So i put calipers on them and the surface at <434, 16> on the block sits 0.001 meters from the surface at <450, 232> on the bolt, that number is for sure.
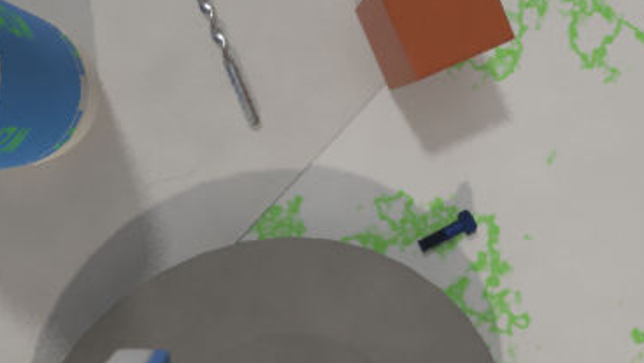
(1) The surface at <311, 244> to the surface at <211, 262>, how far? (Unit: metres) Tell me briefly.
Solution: Estimated: 0.04 meters.
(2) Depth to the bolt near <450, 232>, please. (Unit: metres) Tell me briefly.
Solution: Around 0.26 meters.
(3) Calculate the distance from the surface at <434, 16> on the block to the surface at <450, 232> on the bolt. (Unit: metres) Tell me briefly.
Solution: I think there's been a mix-up: it looks like 0.1 meters, not 0.001 meters.
